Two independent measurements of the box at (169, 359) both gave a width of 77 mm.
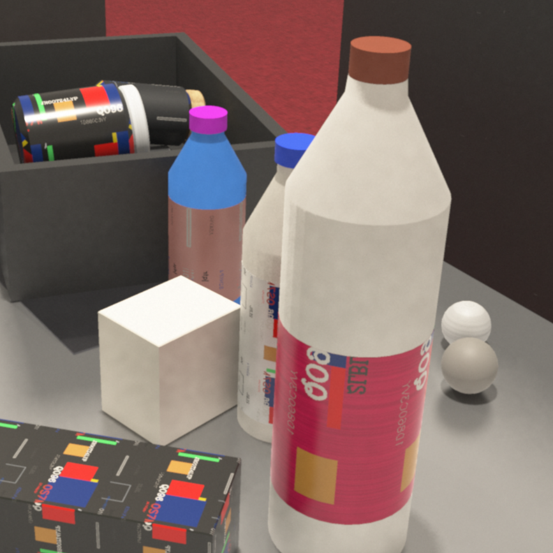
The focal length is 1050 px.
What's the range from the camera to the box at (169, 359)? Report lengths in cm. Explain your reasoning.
True size ≈ 7.7 cm (as stated)
Edge pixels: (100, 363), (238, 357)
Apparent size = √((238 - 100)² + (363 - 357)²) = 138 px
Depth = focal length · true size / apparent size = 1050 · 7.7 / 138 = 58.6 cm
